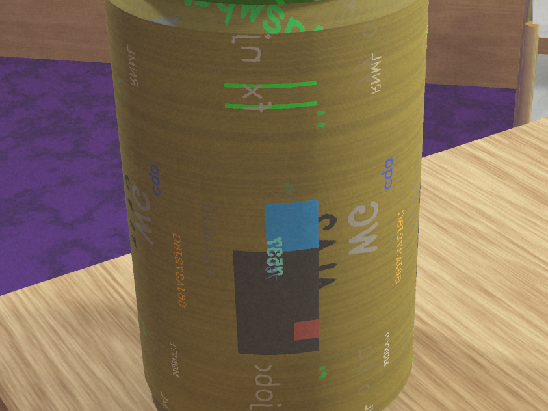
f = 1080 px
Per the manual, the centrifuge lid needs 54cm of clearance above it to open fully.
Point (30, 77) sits 294cm from the camera.
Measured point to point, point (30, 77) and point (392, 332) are 274.7cm apart.
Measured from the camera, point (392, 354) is 31.3cm away.
